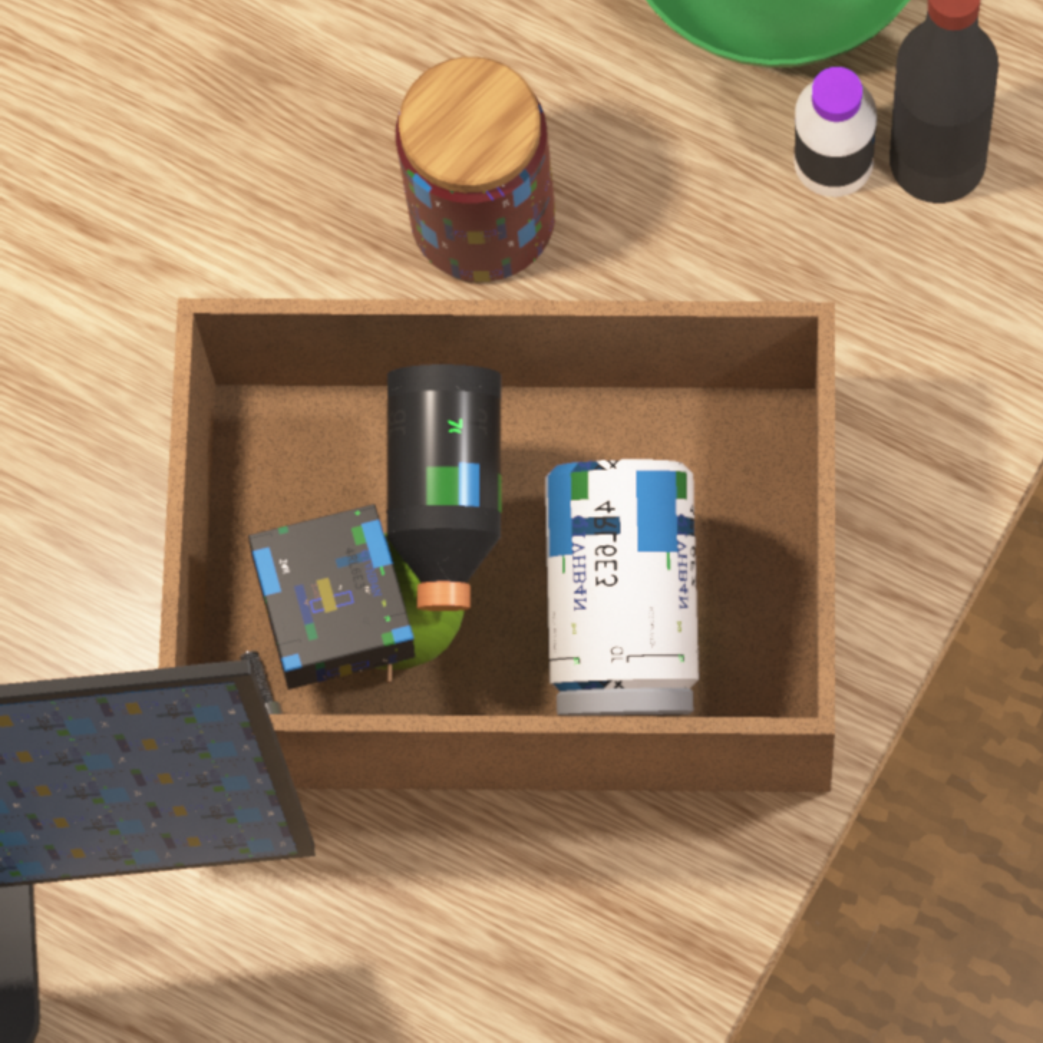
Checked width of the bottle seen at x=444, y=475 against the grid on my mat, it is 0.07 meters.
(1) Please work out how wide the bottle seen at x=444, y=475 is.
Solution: 0.07 meters
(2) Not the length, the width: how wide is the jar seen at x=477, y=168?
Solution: 0.09 meters
